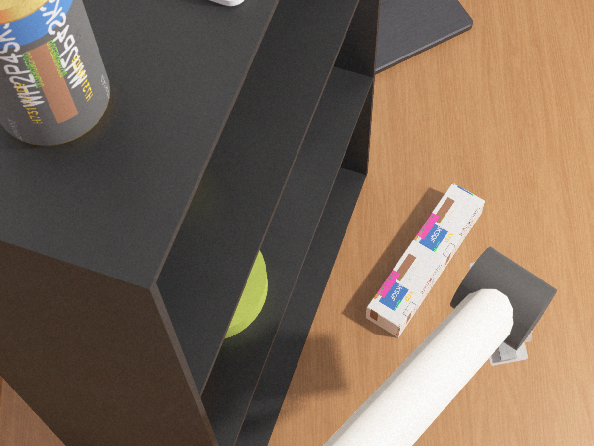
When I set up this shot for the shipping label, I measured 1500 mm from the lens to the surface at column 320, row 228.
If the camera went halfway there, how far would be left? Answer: 750 mm
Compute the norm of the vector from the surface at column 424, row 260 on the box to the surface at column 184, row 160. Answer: 800 mm
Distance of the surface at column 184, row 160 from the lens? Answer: 681 mm
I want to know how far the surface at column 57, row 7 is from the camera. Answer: 582 mm
